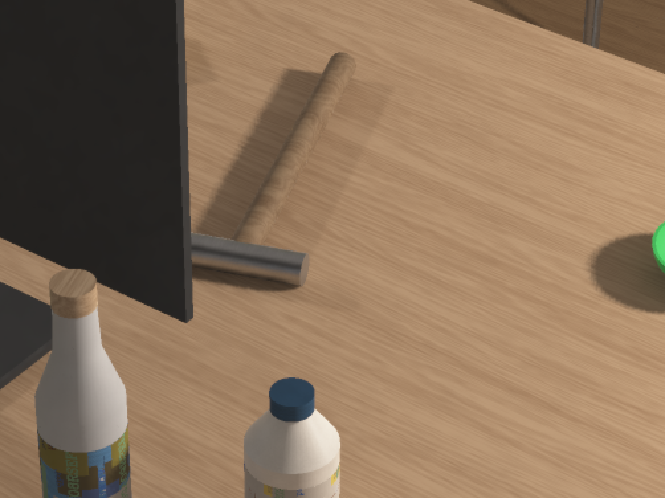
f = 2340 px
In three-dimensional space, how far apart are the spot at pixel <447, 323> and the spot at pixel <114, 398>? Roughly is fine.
Going straight from the spot at pixel <447, 323> to the spot at pixel <114, 398> covers 0.4 m.

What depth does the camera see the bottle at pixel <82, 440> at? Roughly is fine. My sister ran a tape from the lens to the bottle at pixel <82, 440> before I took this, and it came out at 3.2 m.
Along the camera's viewing axis, the bottle at pixel <82, 440> is 3.2 m out.

